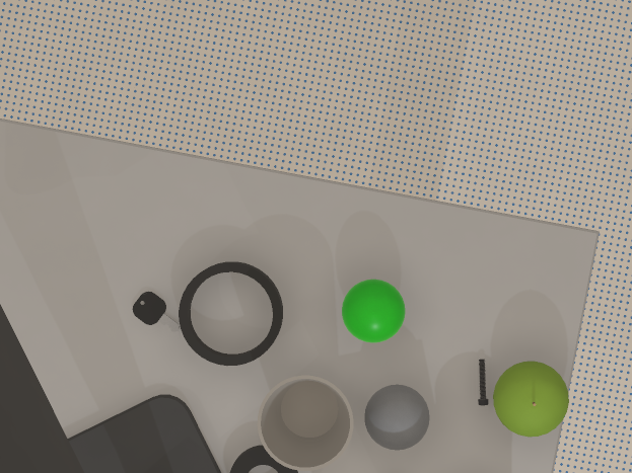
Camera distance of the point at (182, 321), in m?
about 1.75 metres
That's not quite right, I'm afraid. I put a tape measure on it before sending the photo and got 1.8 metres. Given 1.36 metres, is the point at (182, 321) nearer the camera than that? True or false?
false
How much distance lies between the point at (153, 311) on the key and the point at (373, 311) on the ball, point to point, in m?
about 0.21 metres
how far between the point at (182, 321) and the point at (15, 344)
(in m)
about 0.19 metres
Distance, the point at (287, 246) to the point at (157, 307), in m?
about 0.13 metres
